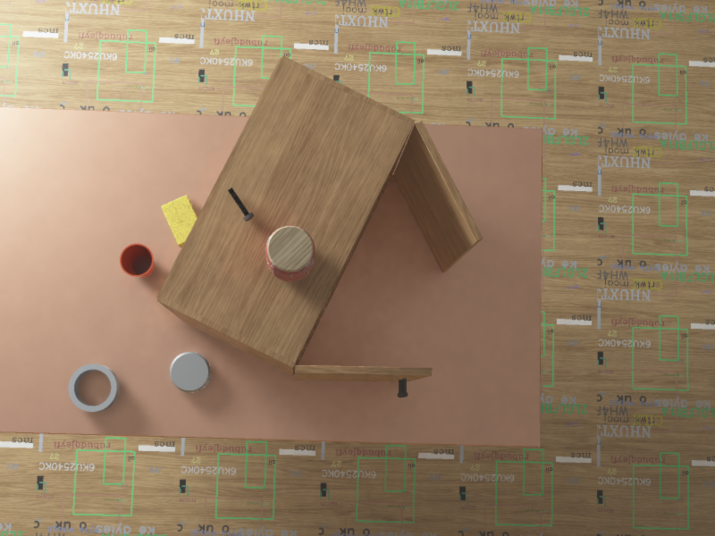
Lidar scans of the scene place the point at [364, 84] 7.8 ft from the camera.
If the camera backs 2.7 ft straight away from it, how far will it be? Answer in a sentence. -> It works out to 10.5 ft.
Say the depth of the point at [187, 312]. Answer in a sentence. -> Along the camera's viewing axis, the point at [187, 312] is 4.9 ft out.
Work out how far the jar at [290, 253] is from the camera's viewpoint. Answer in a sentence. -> The range from the camera to the jar at [290, 253] is 4.6 ft.
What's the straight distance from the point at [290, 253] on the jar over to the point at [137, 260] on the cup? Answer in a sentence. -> The direct distance between the point at [290, 253] on the jar and the point at [137, 260] on the cup works out to 1.7 ft.
